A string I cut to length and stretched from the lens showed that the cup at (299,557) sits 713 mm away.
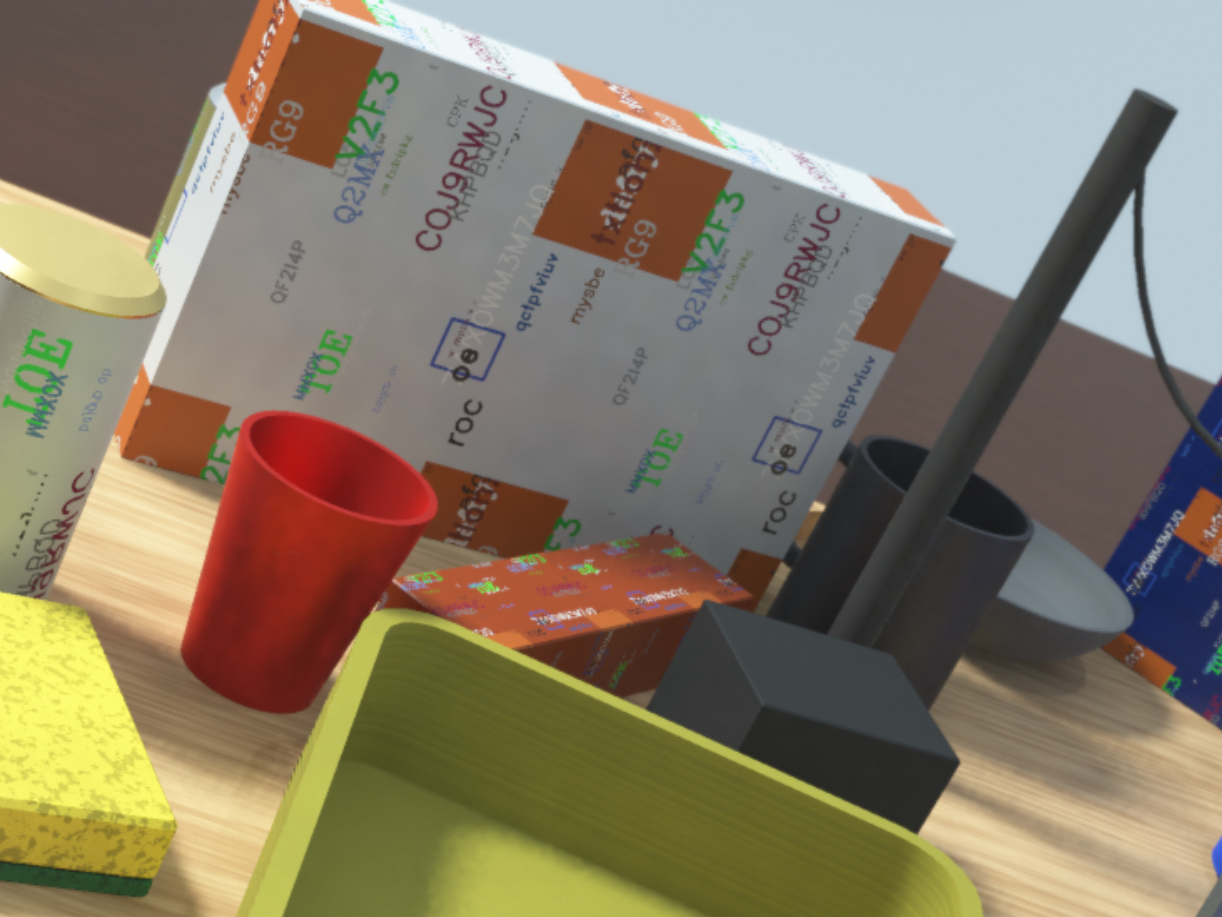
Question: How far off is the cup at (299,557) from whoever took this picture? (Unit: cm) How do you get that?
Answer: Distance from the camera = 71.3 cm (from the question)
There's nothing to calculate: the depth is 71.3 cm.
